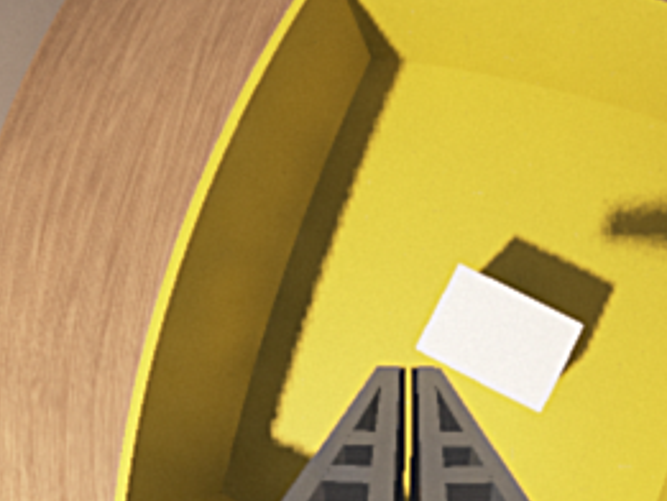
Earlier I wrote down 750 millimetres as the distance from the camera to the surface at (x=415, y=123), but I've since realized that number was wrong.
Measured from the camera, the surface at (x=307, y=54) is 214 millimetres away.
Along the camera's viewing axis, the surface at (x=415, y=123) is 252 millimetres out.
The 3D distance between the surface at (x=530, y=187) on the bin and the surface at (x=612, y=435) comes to 139 millimetres.
